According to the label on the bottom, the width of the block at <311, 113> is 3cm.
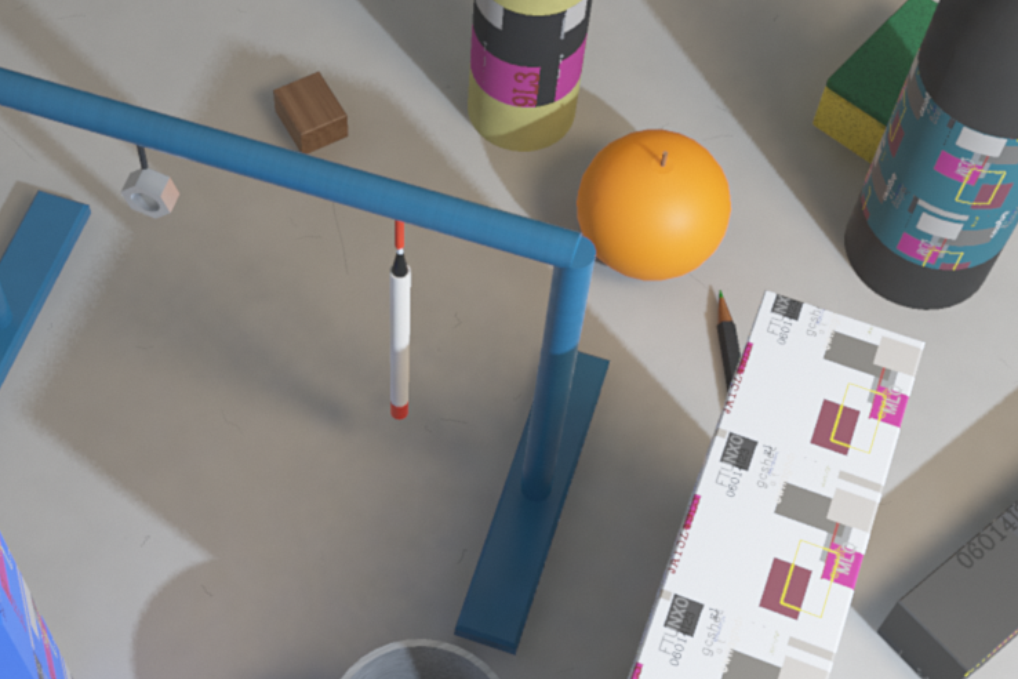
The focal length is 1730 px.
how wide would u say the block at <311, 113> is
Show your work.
True span = 3.0 cm (given)
Answer: 3.0 cm
